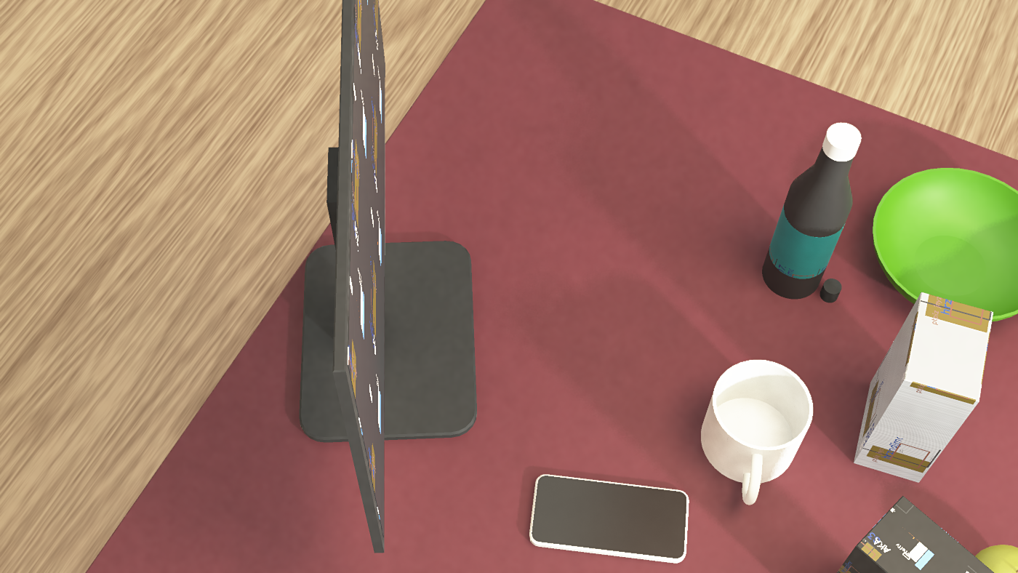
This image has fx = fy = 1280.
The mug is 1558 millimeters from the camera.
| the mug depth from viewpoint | 1558 millimeters. |
